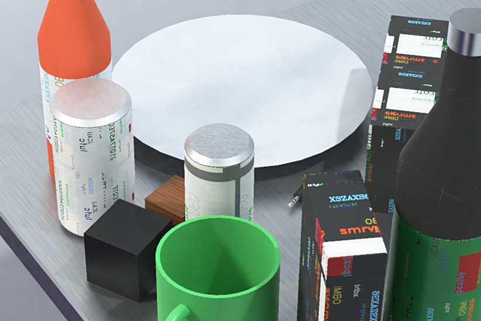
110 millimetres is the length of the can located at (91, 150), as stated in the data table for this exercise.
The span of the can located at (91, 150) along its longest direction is 110 millimetres.
